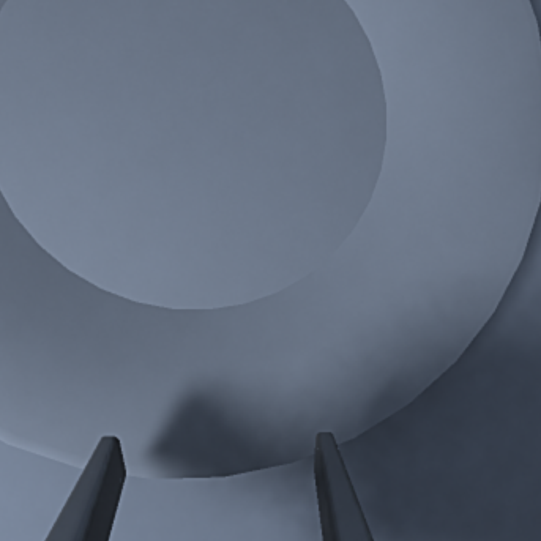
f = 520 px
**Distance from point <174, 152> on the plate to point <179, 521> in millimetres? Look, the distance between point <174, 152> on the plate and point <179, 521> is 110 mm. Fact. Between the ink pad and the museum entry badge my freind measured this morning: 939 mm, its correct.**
110

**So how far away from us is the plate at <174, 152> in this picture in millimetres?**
160

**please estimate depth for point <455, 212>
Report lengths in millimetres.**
162

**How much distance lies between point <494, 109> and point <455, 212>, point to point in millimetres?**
34

